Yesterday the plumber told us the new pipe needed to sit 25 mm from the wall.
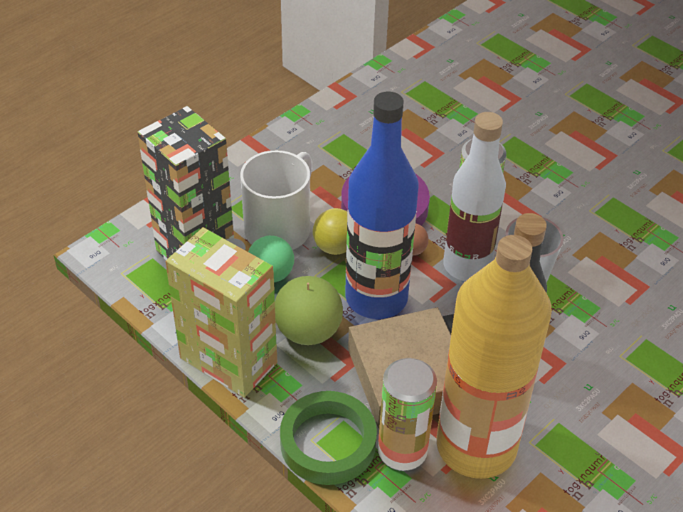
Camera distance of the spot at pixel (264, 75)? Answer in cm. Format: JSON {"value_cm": 306.2}
